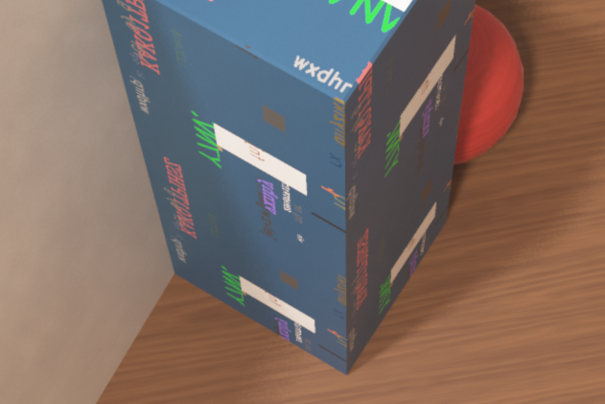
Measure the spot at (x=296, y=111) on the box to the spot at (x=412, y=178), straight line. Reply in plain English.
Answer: approx 10.1 cm
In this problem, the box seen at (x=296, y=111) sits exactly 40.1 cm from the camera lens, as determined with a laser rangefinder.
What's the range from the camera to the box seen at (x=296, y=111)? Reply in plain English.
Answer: It's 40.1 cm, as stated.
